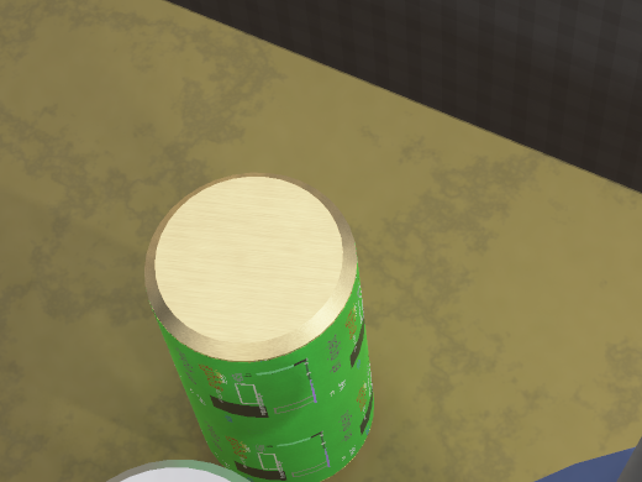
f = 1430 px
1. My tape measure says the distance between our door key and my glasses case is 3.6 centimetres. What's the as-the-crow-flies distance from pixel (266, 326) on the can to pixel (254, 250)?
Around 2.6 centimetres
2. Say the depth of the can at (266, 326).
Around 42.4 centimetres
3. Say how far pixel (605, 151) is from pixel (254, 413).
Around 38.3 centimetres
